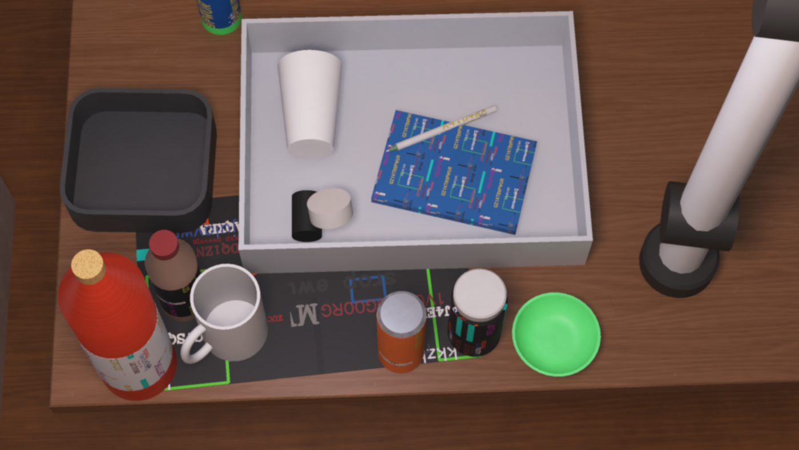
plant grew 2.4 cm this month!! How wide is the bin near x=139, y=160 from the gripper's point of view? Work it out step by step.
Depth ≈ 175.4 cm
Endpoints: (62, 159), (214, 161)
Span in pixels = √((214 − 62)² + (161 − 159)²) = 152 px
Focal length ≈ 1490 px
Actual span = depth × span in pixels ÷ focal length = 175.4 × 152 ÷ 1490 = 17.9 cm
